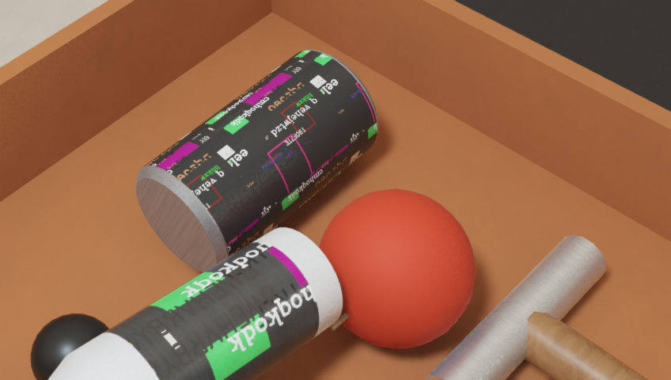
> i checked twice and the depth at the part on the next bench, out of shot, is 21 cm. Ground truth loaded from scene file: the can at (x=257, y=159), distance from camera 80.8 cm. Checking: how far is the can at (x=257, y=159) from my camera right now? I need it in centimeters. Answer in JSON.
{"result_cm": 80.8}
